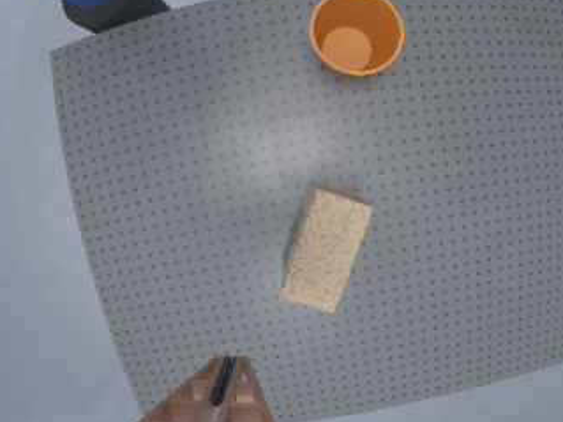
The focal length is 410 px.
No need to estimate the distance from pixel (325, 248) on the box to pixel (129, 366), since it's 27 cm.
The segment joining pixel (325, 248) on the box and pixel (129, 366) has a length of 27 cm.
